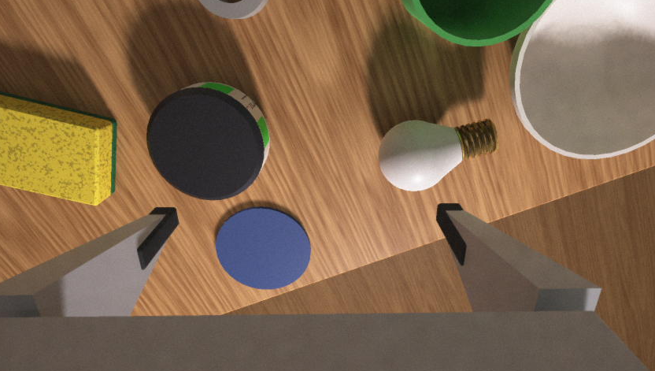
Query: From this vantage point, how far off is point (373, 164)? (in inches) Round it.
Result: 12 inches or so.
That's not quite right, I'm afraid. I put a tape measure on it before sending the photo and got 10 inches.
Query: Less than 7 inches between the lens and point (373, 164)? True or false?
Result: false
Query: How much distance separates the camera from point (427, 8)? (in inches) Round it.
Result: It's 8 inches away.
